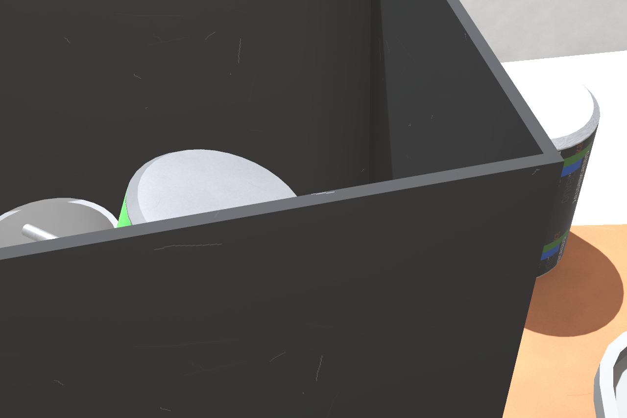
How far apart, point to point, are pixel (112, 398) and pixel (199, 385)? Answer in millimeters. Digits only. 28
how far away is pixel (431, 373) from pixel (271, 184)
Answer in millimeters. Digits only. 126
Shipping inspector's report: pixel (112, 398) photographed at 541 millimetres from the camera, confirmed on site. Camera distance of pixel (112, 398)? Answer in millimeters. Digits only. 541
